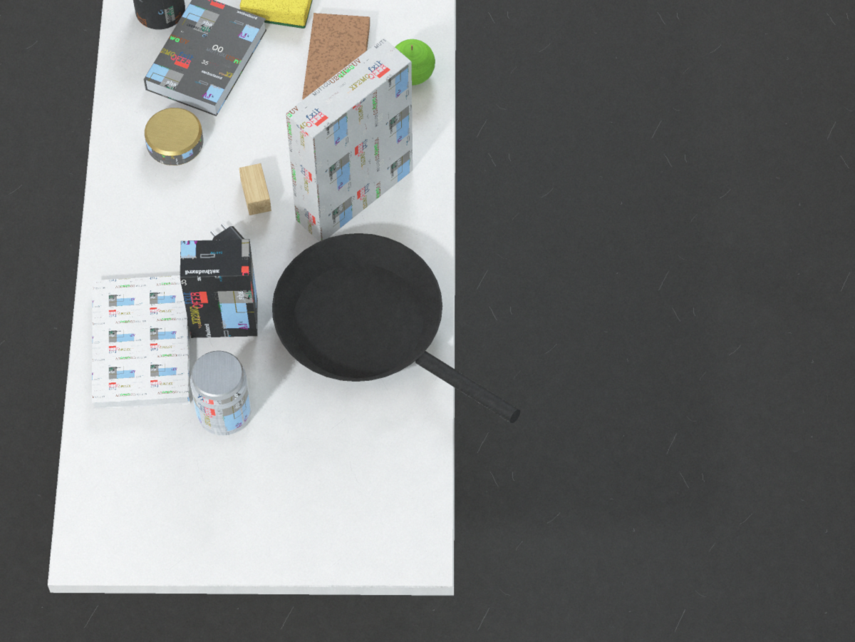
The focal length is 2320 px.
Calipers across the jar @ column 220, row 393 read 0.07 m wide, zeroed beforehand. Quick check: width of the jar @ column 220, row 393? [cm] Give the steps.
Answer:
Real size ~ 7.0 cm (from the question)
Answer: 7.0 cm
